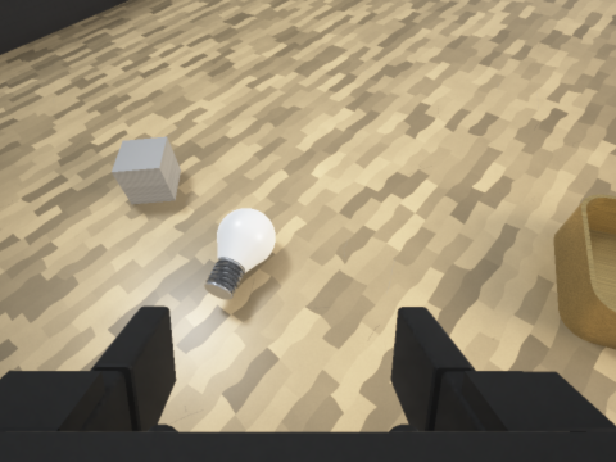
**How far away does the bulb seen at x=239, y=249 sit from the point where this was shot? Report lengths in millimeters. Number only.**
193

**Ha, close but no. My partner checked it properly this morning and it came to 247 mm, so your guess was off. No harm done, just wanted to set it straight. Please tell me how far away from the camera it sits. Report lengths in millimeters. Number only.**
247

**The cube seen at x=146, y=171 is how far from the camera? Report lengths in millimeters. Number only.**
293

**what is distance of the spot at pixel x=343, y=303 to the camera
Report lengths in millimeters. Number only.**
259

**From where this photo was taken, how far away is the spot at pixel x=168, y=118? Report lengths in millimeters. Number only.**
400

